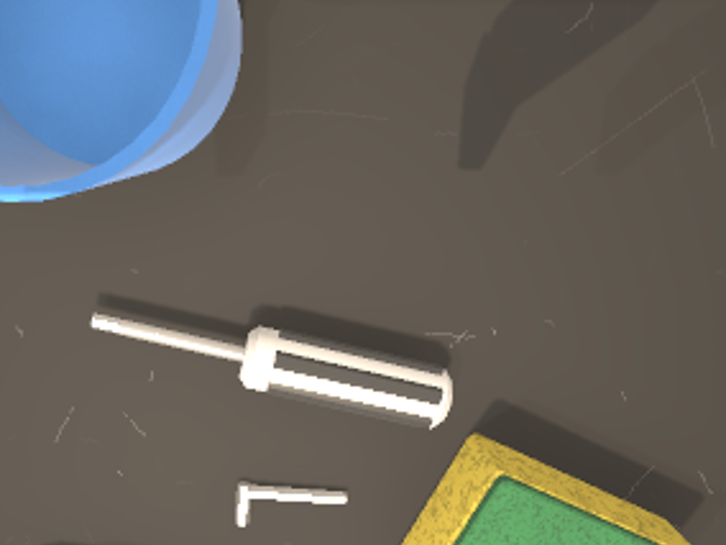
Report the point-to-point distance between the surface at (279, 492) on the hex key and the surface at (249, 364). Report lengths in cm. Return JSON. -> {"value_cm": 6.2}
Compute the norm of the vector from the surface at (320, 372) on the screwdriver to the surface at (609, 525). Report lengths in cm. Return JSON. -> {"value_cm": 11.2}
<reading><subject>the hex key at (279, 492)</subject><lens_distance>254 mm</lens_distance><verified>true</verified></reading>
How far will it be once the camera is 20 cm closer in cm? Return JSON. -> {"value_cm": 5.4}
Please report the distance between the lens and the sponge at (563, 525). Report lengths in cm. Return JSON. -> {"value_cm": 23}
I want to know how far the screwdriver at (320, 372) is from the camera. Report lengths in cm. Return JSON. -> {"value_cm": 22.8}
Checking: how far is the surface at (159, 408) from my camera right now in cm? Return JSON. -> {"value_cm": 24.6}
